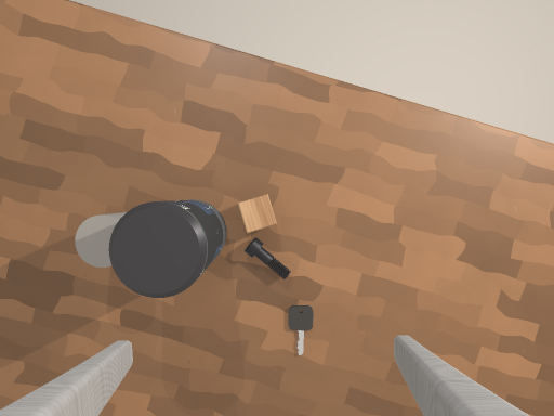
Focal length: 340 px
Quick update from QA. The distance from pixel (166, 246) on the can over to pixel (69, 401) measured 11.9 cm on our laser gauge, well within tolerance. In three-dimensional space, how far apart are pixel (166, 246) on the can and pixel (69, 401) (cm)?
11.9

